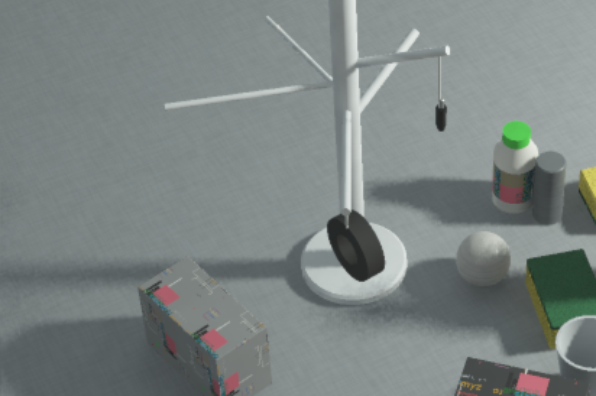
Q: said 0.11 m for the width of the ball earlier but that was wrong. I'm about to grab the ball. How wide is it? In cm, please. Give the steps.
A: Distance from the camera: about 189.2 cm
Endpoints: (456, 258), (509, 258)
Span in pixels = 509 - 456 = 53 px
Focal length: about 1830 px
Actual span = distance from the camera * span in pixels / focal length = 189.2 * 53 / 1830 = 5.5 cm
